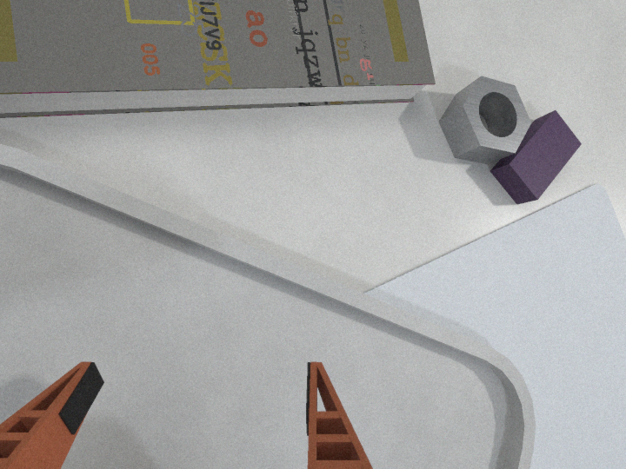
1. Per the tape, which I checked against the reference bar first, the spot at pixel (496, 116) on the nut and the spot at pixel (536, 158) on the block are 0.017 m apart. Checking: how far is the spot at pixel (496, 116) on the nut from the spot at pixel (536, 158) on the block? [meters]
0.017 m
